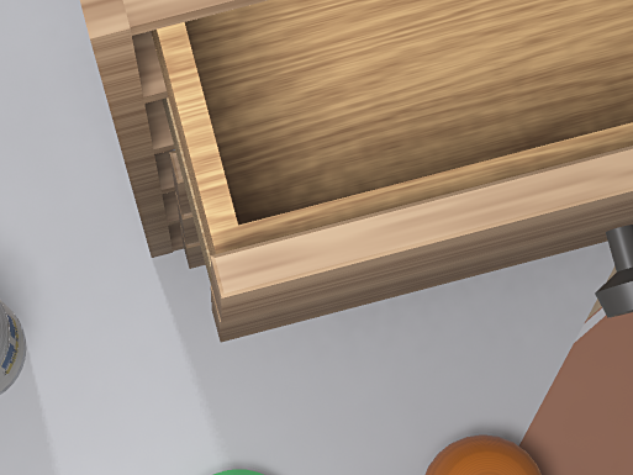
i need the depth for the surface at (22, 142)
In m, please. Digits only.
1.162
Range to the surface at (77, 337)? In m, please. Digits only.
1.151
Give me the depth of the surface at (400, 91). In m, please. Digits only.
0.727
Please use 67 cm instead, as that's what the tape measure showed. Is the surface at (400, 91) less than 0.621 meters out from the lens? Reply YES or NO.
NO
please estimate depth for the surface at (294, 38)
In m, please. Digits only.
0.671
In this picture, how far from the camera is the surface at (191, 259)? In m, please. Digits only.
1.019
